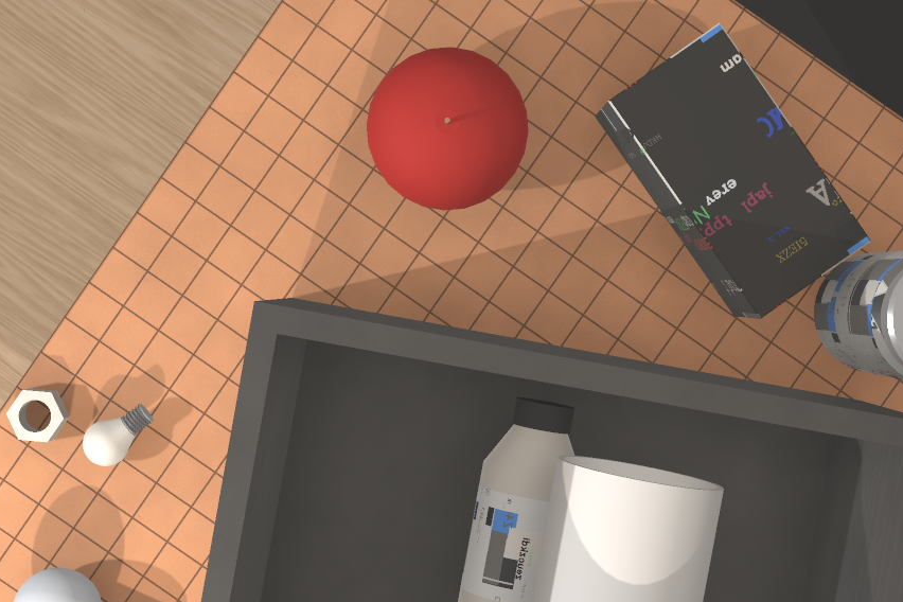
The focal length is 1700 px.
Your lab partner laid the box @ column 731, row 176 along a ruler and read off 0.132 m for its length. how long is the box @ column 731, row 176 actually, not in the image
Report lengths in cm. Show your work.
Real size ≈ 13.2 cm (your figure)
So the length is 13.2 cm.
